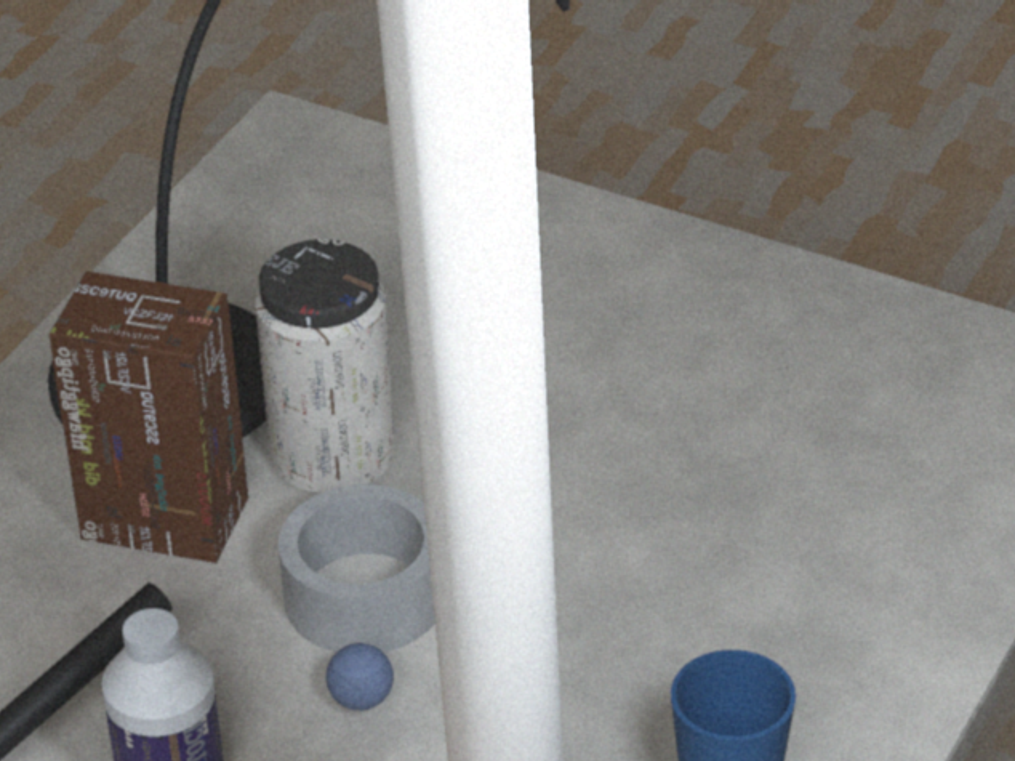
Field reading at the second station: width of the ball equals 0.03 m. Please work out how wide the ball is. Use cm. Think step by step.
Actual span = 3.0 cm (from the question)
Answer: 3.0 cm
